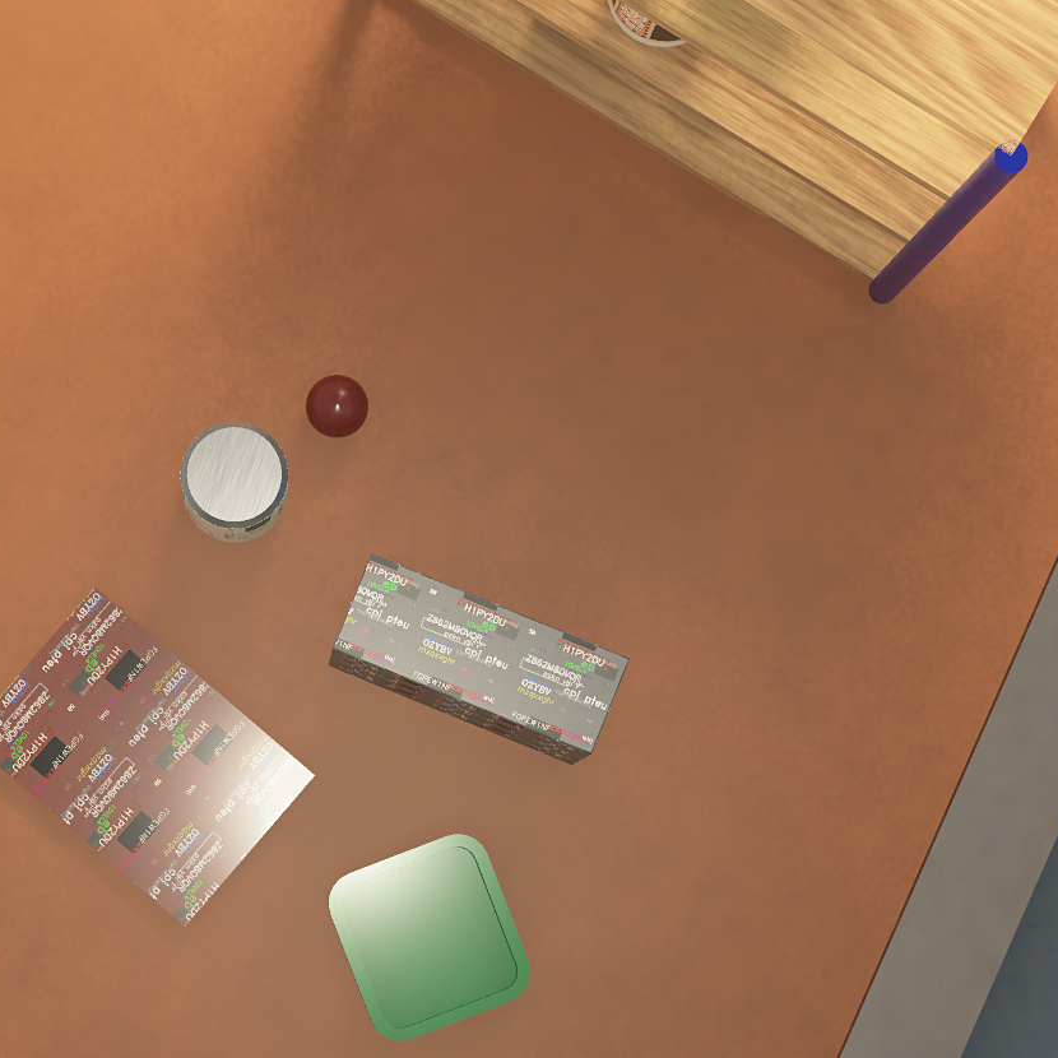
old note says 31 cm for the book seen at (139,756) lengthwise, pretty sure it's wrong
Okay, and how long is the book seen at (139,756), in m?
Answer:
Probably 0.18 m.
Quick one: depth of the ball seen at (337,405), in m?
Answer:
Approximately 3.3 m.
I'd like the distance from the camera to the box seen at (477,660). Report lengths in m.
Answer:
About 3.13 m.
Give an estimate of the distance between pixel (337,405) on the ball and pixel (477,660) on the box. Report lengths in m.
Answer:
About 0.25 m apart.
